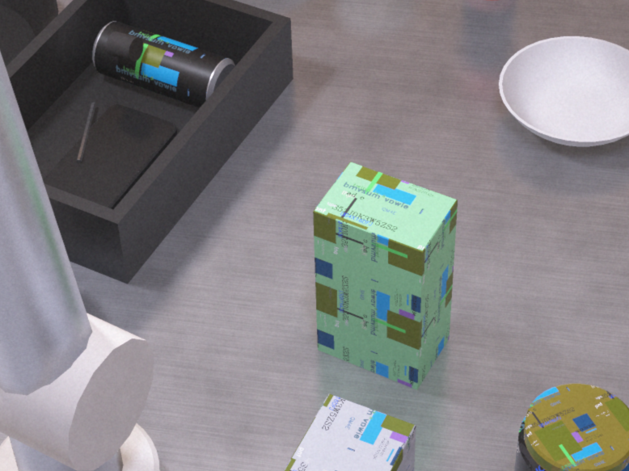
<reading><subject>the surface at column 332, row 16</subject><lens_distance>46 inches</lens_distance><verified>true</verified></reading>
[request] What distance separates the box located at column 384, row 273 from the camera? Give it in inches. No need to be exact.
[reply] 34 inches.
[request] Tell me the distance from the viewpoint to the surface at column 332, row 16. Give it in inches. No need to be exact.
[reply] 46 inches.
